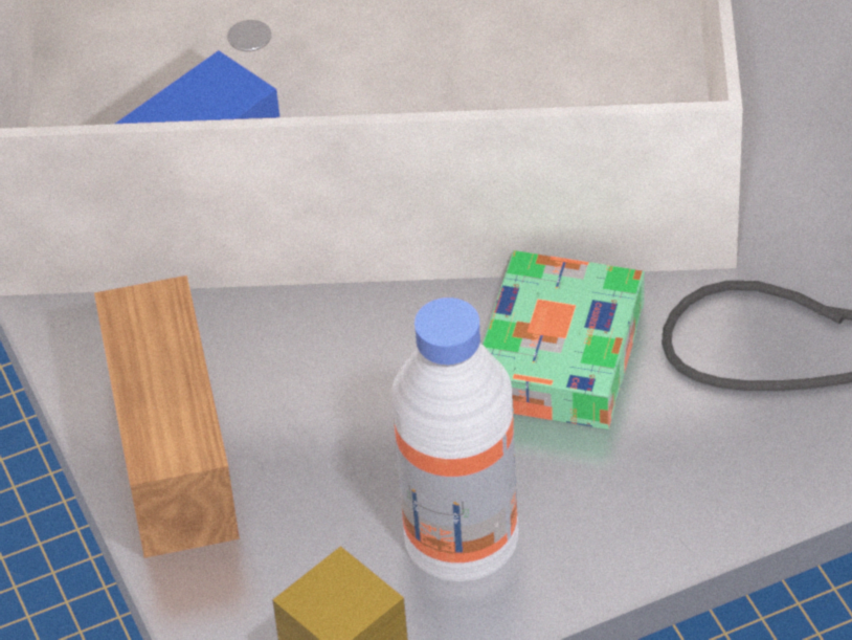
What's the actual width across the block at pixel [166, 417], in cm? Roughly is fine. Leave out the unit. 5
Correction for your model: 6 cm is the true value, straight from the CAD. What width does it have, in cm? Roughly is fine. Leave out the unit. 6
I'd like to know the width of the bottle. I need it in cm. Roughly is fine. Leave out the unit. 7
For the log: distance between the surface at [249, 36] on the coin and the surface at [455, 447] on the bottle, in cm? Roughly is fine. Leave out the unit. 53
